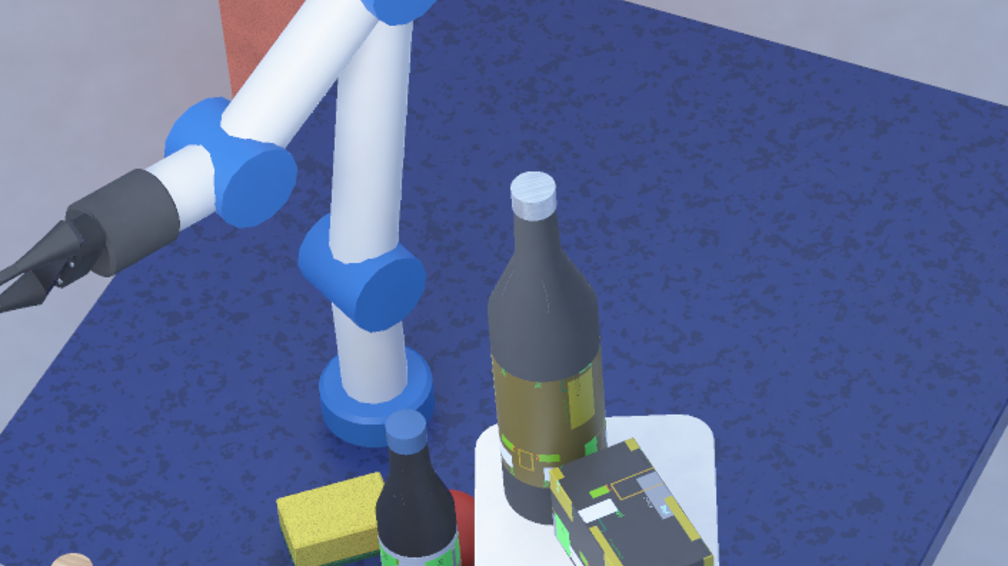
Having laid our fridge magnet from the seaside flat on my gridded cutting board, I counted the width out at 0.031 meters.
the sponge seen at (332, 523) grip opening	0.07 meters
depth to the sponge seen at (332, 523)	3.59 meters
